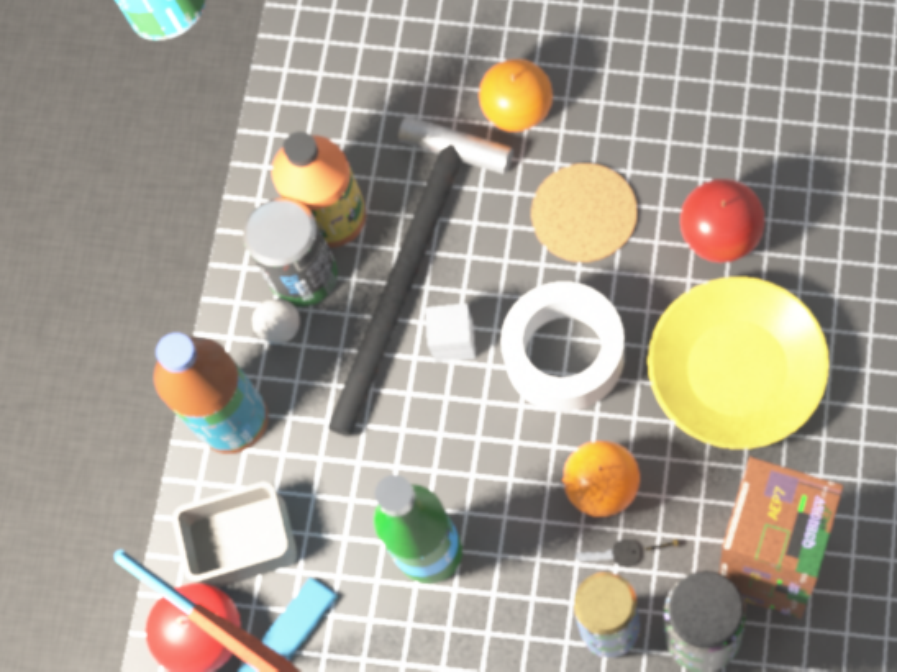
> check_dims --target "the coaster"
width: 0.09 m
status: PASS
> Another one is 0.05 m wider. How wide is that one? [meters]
0.14 m.
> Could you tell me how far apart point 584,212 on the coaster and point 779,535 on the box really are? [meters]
Around 0.4 m.
